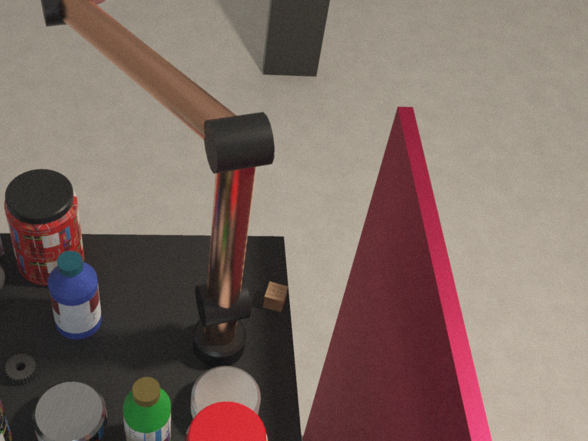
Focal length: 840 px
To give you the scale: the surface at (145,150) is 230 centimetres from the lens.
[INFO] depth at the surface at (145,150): 230 centimetres
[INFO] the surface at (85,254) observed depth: 118 centimetres
